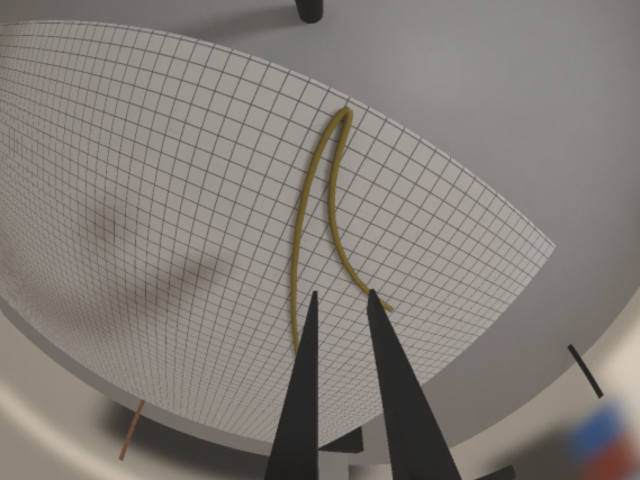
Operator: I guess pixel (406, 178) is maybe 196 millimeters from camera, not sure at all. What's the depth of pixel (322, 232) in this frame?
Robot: Approximately 256 millimeters.
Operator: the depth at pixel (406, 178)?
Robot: Approximately 228 millimeters.
